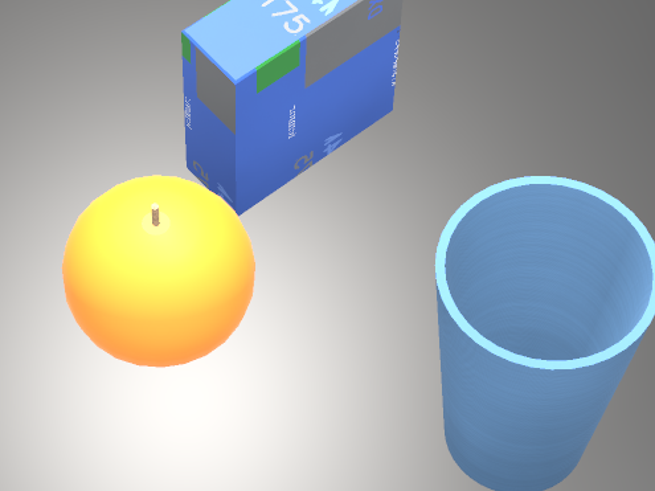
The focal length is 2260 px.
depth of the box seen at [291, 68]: 30 inches
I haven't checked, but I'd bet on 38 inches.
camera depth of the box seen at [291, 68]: 30 inches
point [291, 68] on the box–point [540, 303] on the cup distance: 5 inches
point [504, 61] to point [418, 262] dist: 4 inches
